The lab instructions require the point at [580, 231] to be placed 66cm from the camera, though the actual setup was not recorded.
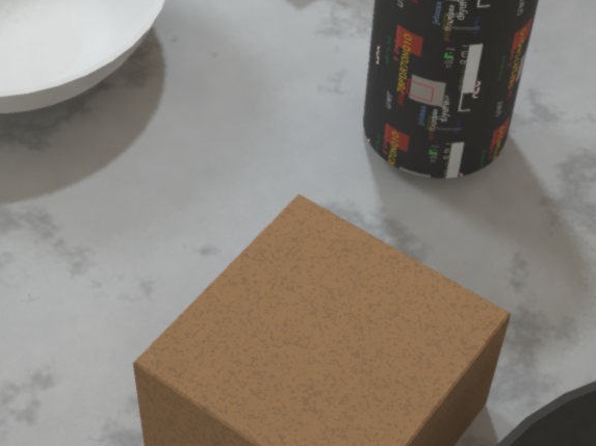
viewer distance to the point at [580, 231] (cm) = 53.2
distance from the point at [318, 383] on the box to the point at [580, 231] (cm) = 17.4
